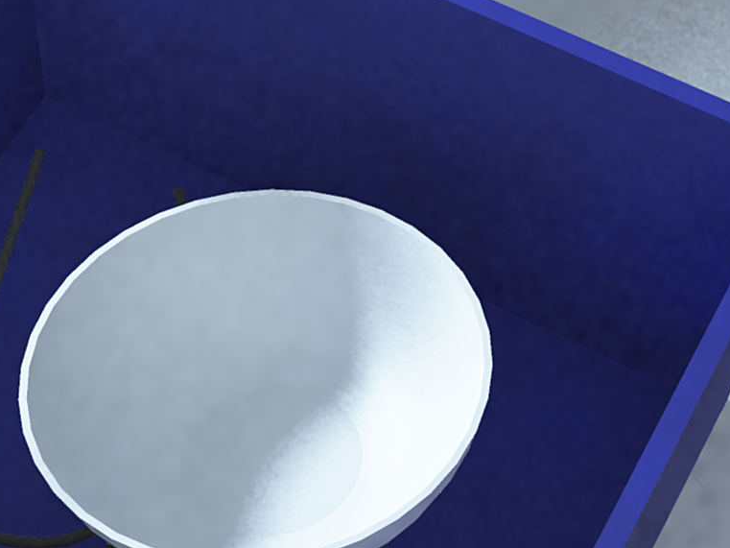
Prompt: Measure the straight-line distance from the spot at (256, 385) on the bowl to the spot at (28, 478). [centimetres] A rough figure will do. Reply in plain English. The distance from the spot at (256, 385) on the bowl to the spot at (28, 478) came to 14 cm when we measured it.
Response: The Euclidean distance from the spot at (256, 385) on the bowl to the spot at (28, 478) measures 14 cm.

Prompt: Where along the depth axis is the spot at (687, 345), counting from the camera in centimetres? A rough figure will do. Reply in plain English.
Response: The depth of the spot at (687, 345) is 85 cm.

